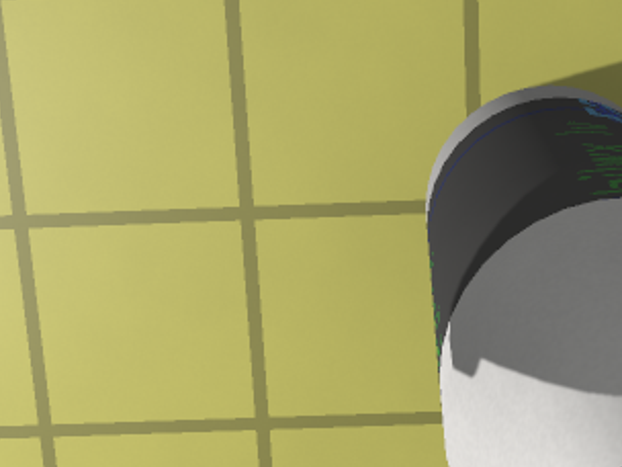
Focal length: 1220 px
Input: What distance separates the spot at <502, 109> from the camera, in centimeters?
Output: 24.2 cm
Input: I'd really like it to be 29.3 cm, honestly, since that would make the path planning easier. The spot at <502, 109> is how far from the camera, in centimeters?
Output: 24.2 cm
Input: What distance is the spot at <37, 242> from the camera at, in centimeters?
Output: 27.1 cm
